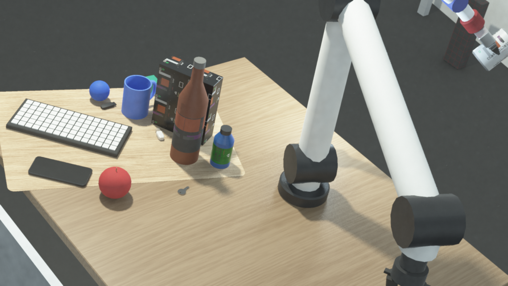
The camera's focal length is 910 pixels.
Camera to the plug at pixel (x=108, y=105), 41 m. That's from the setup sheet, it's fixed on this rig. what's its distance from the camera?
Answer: Roughly 2.51 m. The 41 m figure must have the wrong number or unit.
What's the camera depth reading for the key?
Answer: 2.29 m
